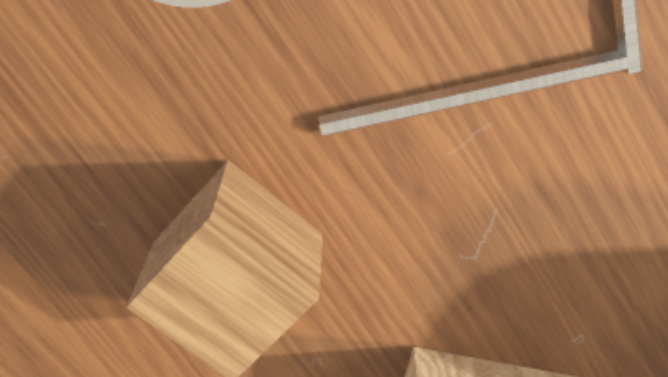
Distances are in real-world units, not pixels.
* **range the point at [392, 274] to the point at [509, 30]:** 3 inches
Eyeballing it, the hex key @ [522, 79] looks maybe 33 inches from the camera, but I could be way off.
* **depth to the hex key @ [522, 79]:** 8.8 inches
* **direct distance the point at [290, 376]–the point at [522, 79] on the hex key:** 4.5 inches
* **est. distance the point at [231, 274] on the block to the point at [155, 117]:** 1.9 inches
